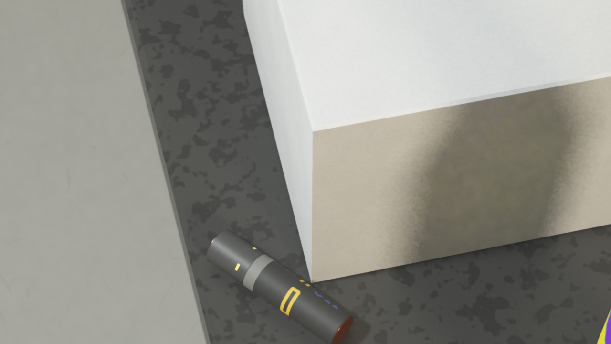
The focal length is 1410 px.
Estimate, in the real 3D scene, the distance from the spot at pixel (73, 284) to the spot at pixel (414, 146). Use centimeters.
86.2cm
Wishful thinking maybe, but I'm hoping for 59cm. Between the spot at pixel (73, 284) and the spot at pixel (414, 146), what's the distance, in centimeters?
86.2cm
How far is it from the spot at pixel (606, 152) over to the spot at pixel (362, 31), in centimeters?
7.5cm
